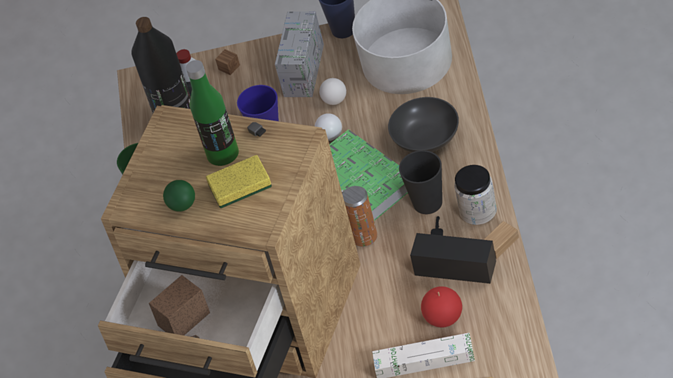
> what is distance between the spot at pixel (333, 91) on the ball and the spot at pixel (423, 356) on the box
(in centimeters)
The spot at pixel (333, 91) on the ball and the spot at pixel (423, 356) on the box are 71 cm apart.
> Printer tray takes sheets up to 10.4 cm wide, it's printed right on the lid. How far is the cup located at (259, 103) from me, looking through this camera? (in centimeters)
The z-distance from the camera to the cup located at (259, 103) is 411 cm.
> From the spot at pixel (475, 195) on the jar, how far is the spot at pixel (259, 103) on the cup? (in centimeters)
The Euclidean distance from the spot at pixel (475, 195) on the jar to the spot at pixel (259, 103) on the cup measures 58 cm.
